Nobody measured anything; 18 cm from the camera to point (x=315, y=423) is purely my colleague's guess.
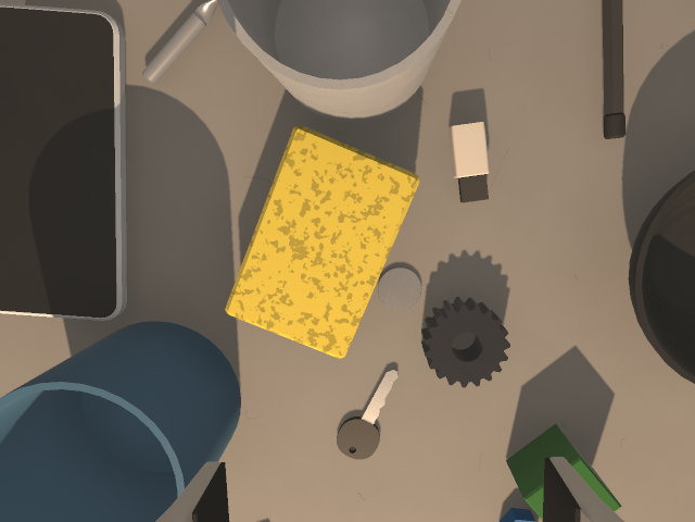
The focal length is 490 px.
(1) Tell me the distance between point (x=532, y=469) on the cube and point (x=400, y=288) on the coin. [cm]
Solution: 11.5 centimetres.
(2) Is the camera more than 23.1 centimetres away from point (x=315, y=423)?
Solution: Yes.
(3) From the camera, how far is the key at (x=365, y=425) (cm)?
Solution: 26.7 centimetres.
